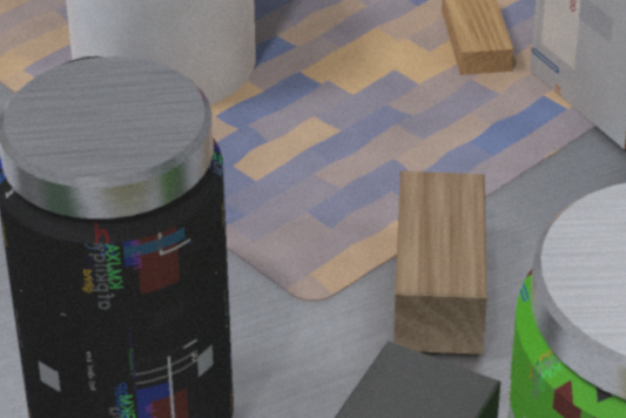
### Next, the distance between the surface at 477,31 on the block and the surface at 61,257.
28.9 cm

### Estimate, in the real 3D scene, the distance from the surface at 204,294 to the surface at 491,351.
12.9 cm

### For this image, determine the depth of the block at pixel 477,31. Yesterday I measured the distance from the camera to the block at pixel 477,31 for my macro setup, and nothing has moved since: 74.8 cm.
74.8 cm

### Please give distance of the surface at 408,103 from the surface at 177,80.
21.2 cm

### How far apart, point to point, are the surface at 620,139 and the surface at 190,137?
24.6 cm

